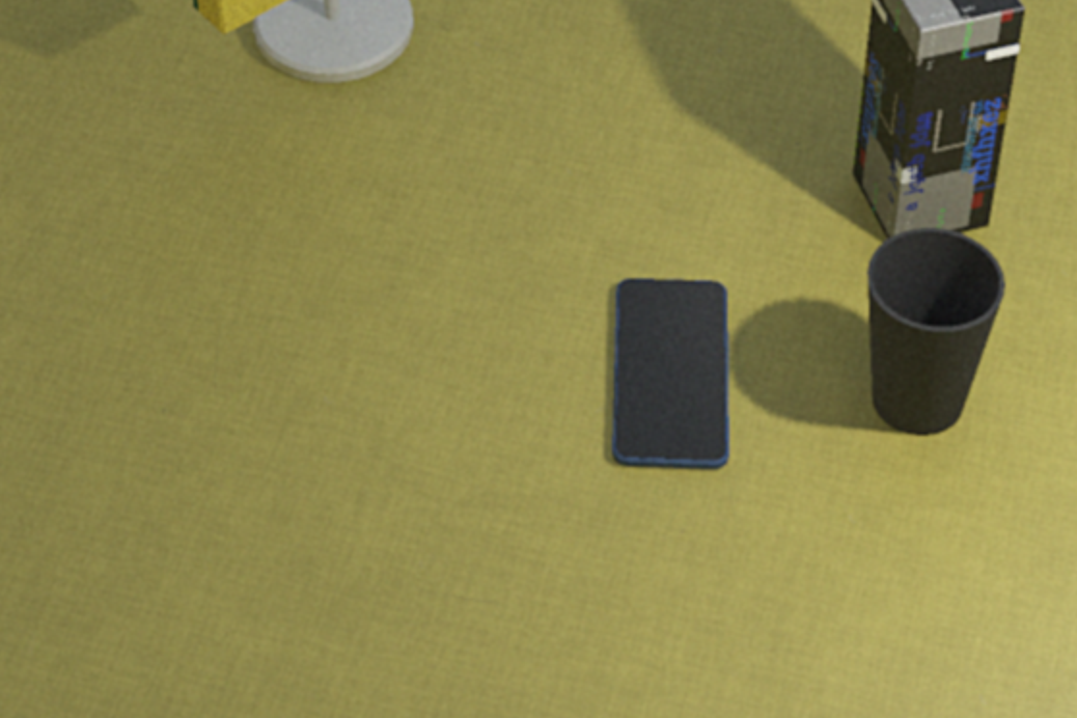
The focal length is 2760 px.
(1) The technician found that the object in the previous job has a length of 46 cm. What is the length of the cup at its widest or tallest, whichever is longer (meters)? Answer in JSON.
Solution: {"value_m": 0.12}
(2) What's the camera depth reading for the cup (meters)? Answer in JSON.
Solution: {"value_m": 1.67}
